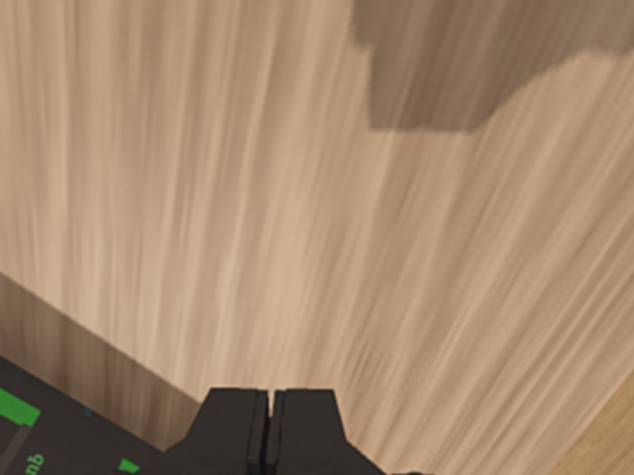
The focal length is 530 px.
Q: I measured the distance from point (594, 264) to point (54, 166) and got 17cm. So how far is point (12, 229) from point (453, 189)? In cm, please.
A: 14.1 cm.
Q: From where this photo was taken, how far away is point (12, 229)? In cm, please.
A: 17.4 cm.
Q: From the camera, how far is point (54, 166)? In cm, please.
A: 16.1 cm.
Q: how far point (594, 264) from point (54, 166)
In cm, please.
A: 17 cm.
